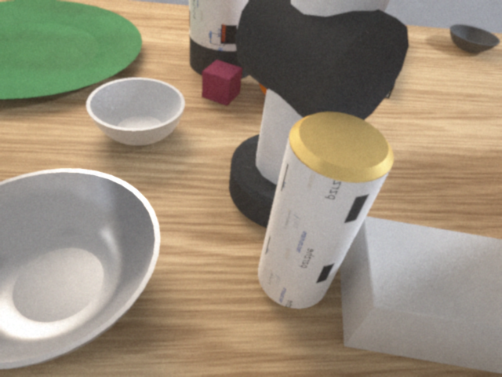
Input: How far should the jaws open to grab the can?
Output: Just about 49 mm.
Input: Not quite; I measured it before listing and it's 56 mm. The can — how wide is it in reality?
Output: It's 56 mm.
